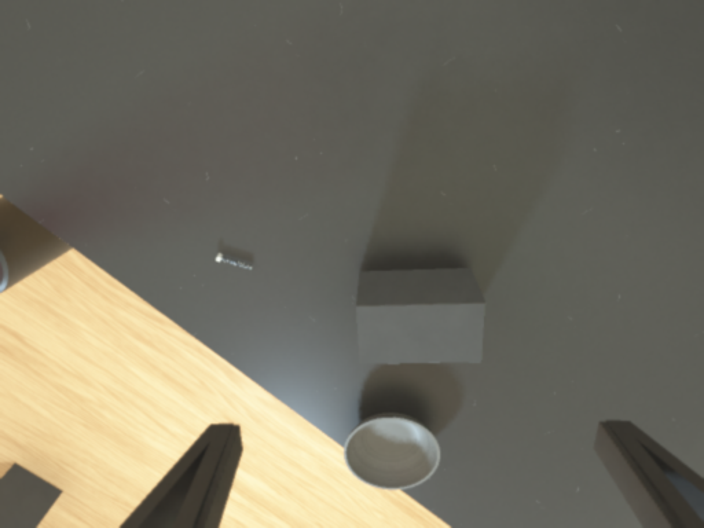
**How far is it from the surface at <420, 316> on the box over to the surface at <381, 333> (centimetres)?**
3.8 cm.

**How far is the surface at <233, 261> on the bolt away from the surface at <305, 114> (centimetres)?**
16.2 cm.

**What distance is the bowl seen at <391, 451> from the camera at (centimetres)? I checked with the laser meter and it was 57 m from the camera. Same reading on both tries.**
I think there's been a mix-up: it looks like 56.6 cm, not 57 m.

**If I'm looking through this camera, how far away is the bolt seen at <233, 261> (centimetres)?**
47.3 cm.

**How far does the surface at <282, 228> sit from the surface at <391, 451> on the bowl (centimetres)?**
30.4 cm.

